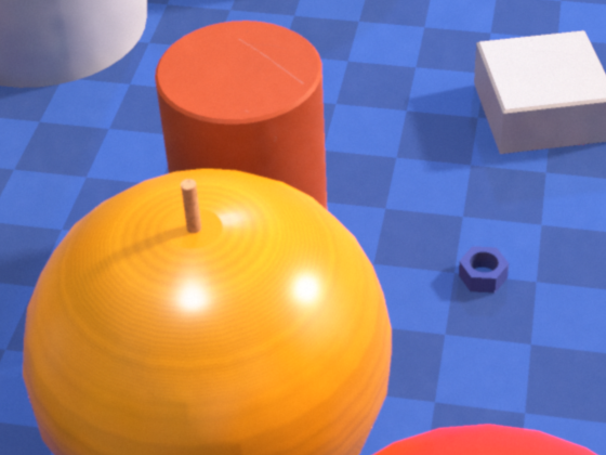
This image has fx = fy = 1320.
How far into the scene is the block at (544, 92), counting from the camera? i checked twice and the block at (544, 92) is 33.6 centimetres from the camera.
33.6 centimetres
